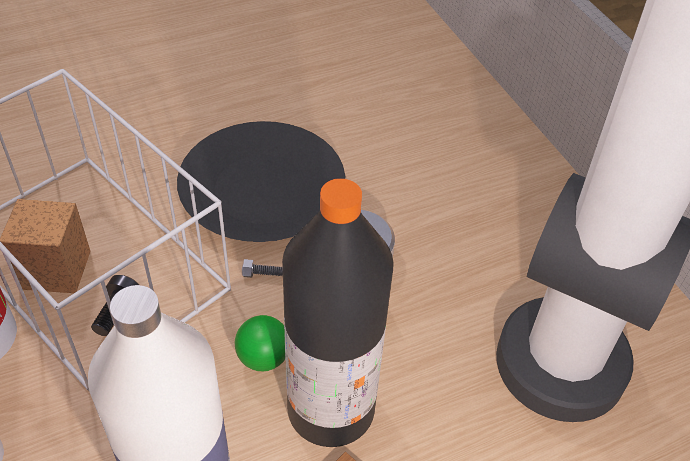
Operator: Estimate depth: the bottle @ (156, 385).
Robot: 54.5 cm
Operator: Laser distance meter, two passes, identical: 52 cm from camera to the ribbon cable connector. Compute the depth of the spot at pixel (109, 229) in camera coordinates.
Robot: 96.9 cm
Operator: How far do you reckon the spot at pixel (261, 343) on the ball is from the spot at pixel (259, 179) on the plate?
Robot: 27.6 cm
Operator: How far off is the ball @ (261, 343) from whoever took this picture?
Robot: 81.2 cm
